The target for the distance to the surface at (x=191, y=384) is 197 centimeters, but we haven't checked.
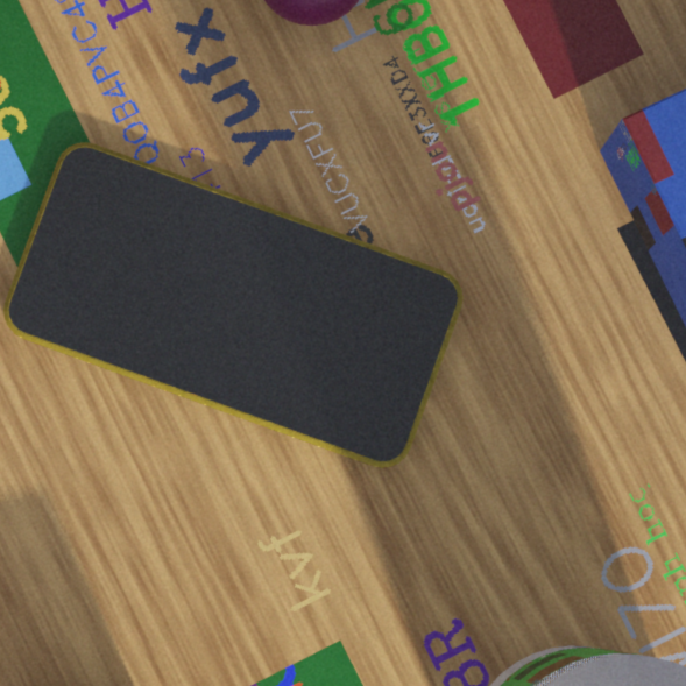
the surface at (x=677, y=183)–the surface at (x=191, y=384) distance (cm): 18
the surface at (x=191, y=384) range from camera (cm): 108
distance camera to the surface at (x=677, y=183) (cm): 102
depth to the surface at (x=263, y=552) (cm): 108
